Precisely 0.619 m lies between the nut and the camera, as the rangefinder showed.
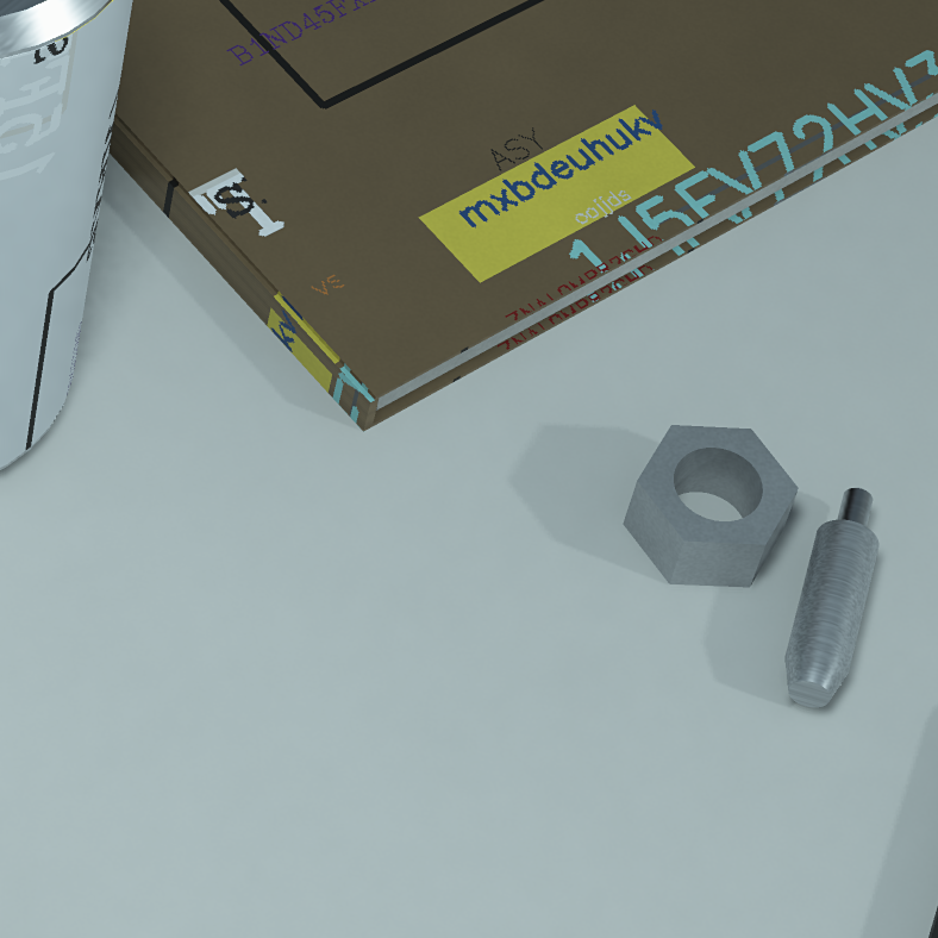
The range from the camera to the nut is 0.619 m.
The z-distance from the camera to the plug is 0.605 m.
